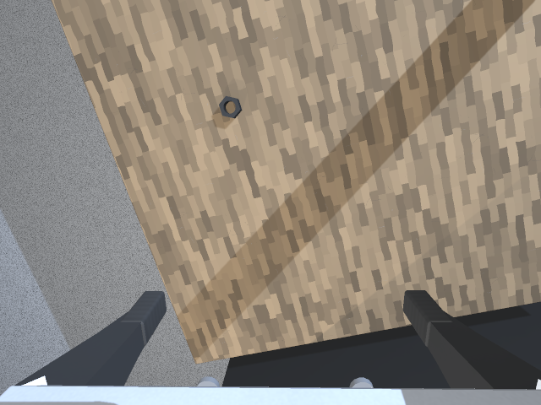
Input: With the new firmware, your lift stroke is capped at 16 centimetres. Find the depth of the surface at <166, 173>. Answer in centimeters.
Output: 43.6 centimetres
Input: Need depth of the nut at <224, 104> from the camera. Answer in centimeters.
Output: 39.4 centimetres
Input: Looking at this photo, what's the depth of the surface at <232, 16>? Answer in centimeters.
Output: 37.8 centimetres
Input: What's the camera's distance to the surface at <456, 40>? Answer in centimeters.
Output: 36.3 centimetres
